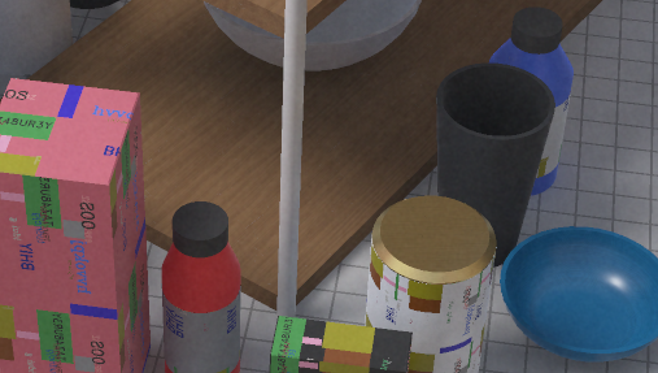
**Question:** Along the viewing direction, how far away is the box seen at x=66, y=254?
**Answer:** 0.903 m

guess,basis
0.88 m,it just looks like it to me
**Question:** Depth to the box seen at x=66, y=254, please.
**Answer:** 0.903 m

